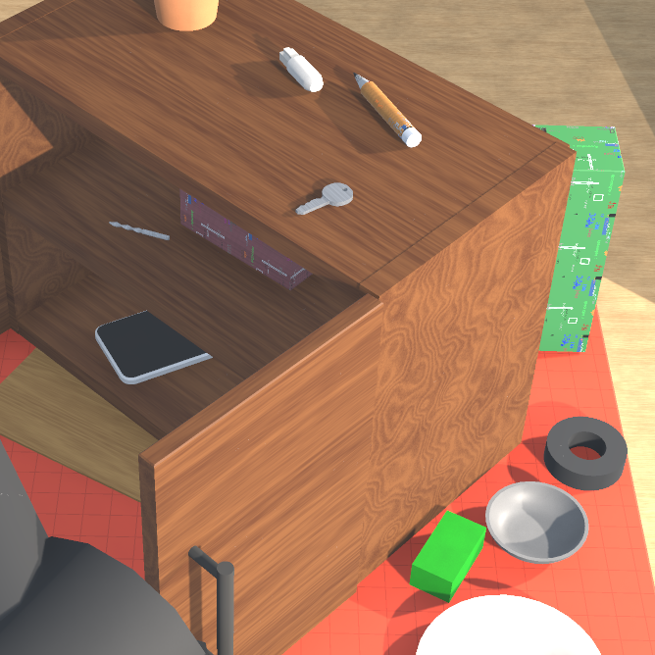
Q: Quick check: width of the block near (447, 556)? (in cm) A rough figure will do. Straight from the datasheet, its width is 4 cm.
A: 4 cm wide.
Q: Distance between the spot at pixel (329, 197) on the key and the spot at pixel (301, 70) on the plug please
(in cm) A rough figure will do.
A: It comes to 15 cm.
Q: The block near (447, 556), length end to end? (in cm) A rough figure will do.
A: 7 cm.
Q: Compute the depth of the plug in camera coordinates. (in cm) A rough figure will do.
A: 124 cm from the camera.
